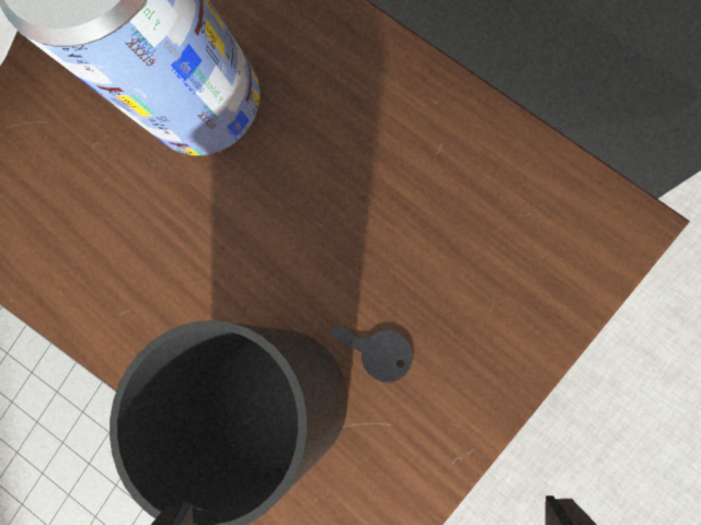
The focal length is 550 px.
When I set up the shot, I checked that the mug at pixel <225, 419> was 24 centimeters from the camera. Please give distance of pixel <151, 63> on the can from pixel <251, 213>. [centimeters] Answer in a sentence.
I get 8.7 centimeters.

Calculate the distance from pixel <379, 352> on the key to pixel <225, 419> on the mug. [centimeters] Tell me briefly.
Straight line: 7.4 centimeters.

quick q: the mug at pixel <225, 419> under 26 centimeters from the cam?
yes

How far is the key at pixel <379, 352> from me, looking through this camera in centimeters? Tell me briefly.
23.6 centimeters from the camera.

